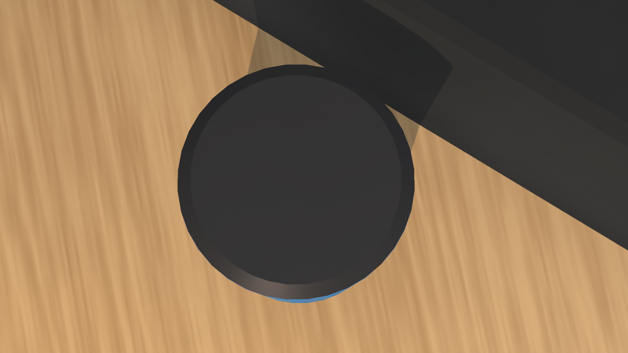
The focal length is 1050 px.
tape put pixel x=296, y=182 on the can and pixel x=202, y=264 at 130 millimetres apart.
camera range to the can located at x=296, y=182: 290 millimetres
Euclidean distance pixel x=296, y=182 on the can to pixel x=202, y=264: 130 millimetres
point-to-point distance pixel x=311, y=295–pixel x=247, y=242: 23 millimetres
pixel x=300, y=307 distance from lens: 408 millimetres
